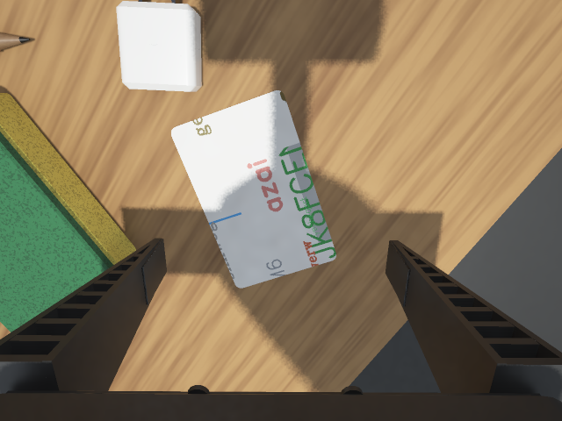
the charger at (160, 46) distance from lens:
142 mm
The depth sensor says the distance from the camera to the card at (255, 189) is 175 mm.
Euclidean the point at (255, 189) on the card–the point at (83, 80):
89 mm
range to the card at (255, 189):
175 mm
